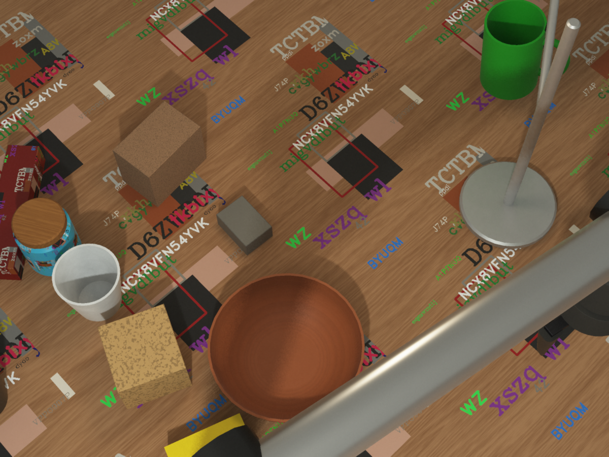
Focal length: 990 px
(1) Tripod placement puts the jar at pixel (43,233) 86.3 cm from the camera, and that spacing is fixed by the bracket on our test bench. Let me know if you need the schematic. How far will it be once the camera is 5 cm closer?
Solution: 81.3 cm
